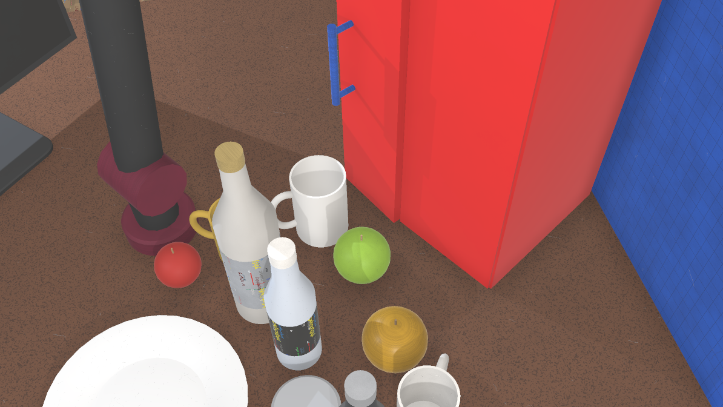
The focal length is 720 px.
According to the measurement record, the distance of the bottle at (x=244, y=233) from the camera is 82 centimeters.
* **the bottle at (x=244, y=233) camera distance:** 82 centimeters.
